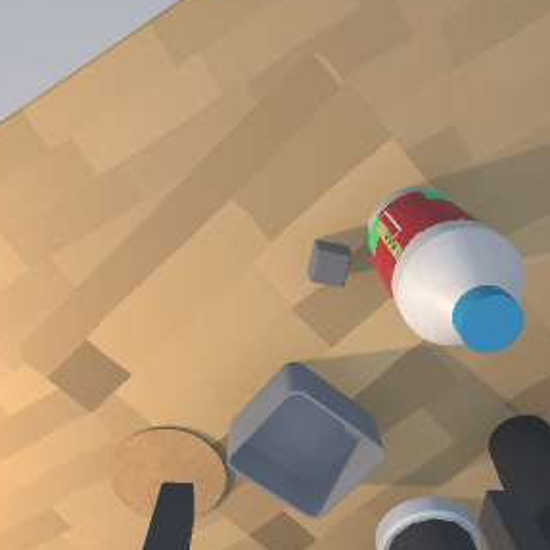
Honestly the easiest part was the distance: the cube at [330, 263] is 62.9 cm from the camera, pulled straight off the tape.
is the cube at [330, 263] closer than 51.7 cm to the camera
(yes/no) no
